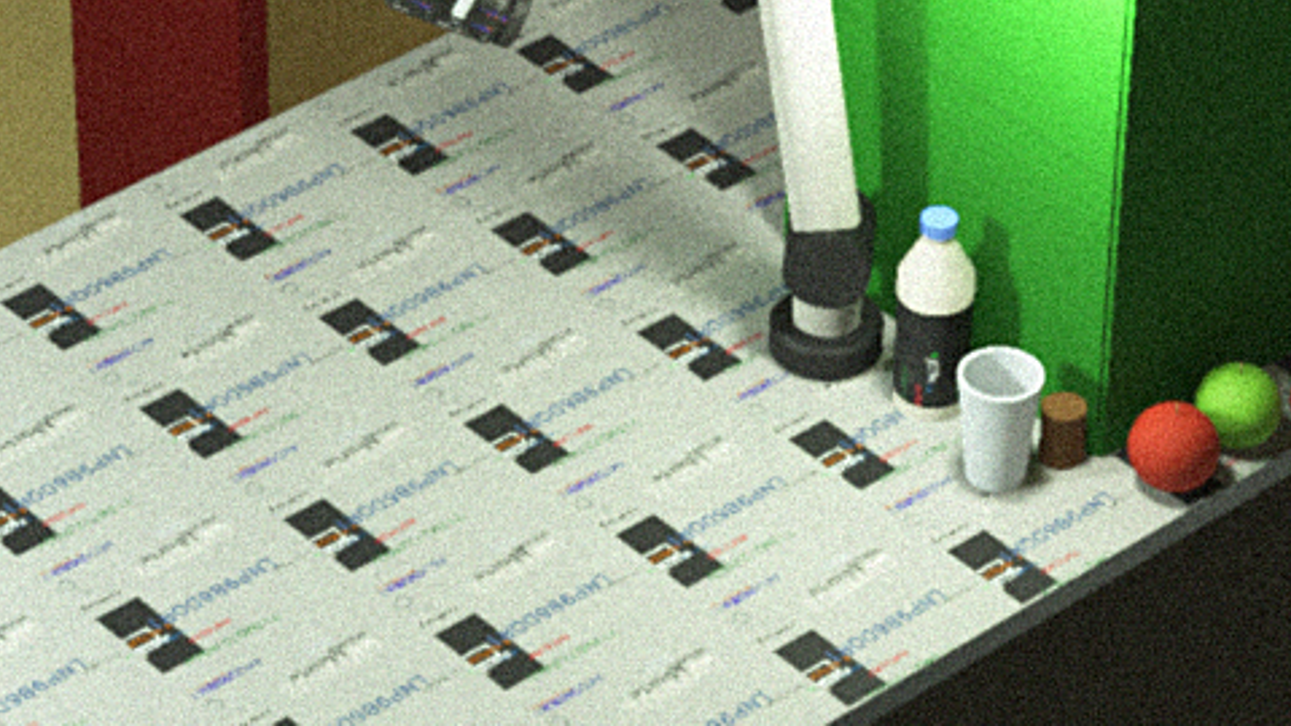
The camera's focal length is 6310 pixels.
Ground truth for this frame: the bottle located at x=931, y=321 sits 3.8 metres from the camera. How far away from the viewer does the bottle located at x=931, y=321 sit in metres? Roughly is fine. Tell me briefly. The bottle located at x=931, y=321 sits 3.8 metres from the camera.
